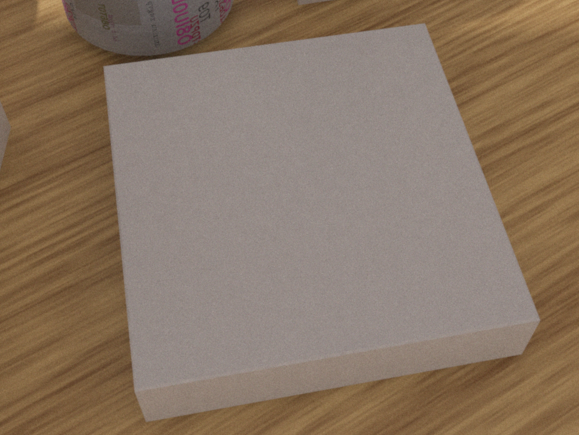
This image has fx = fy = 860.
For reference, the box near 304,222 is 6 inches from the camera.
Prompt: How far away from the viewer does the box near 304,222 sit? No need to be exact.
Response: 6 inches

